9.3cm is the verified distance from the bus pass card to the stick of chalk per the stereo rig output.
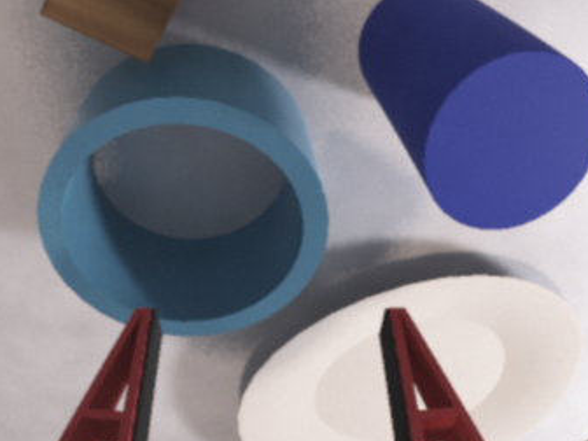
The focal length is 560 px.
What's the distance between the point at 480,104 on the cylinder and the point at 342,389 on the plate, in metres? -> 0.21 m
